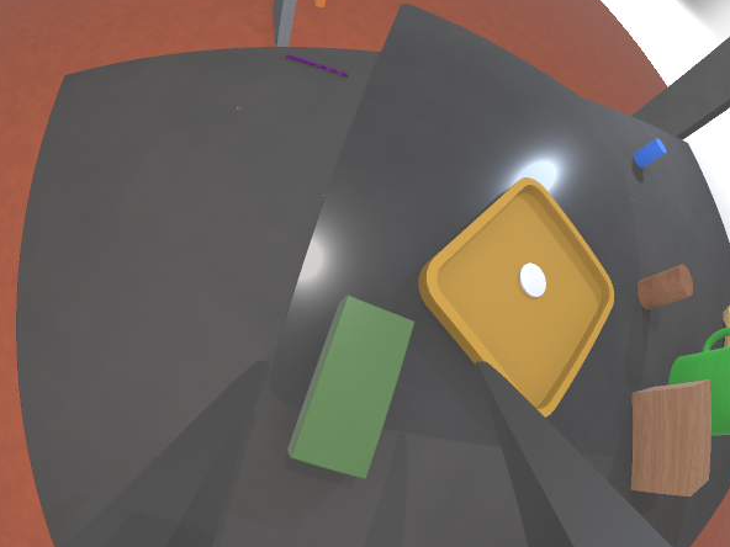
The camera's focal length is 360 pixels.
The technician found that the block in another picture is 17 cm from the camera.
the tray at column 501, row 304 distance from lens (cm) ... 23
